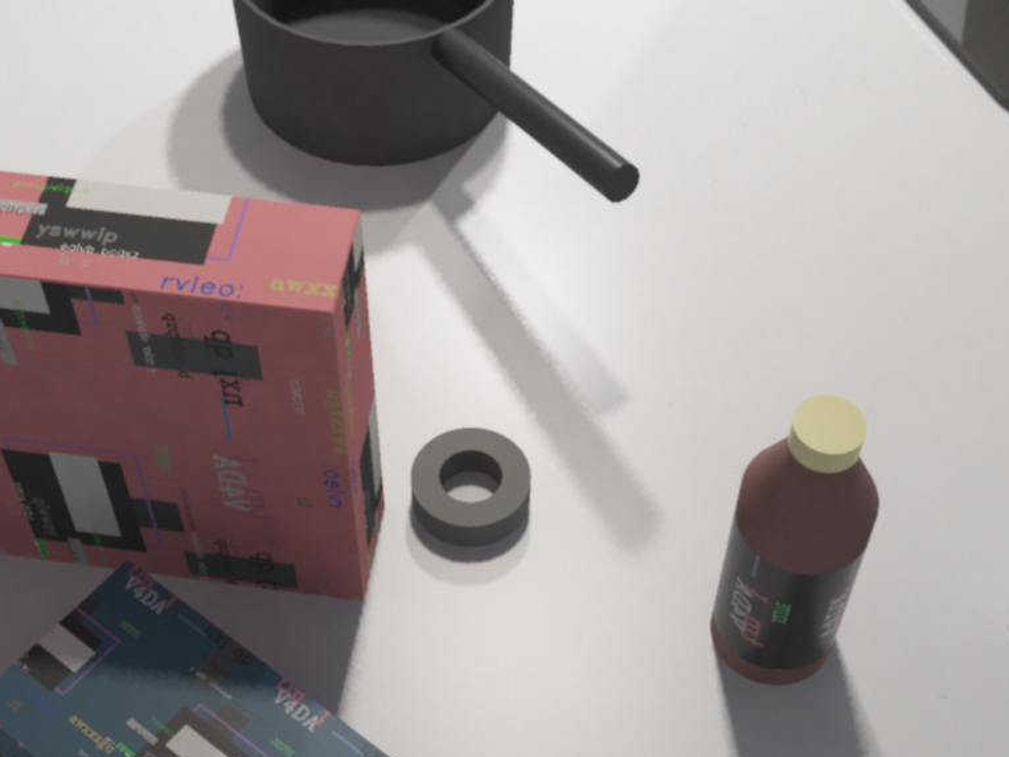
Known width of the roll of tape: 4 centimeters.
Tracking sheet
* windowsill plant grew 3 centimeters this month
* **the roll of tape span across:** 4 centimeters
